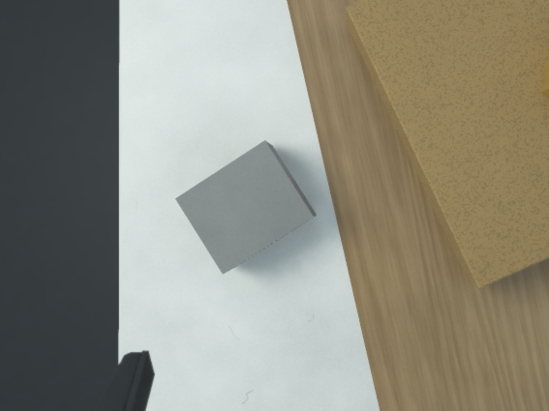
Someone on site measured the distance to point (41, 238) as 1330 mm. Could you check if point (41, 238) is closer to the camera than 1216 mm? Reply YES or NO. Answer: NO
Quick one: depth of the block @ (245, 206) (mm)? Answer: 309
